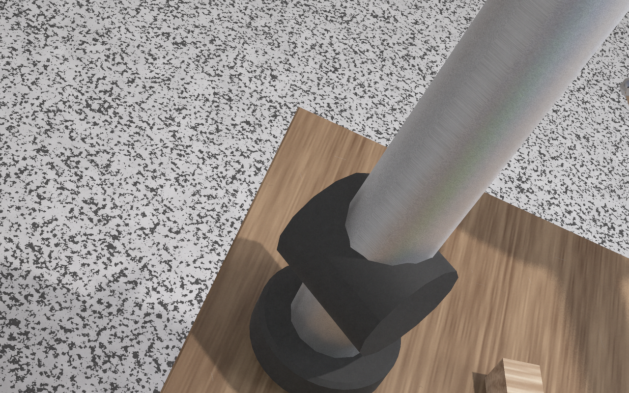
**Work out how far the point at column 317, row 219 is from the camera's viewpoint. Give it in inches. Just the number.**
26.9

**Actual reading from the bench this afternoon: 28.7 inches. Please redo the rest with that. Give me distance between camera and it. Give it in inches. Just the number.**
28.7

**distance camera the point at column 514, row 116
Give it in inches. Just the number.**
24.2

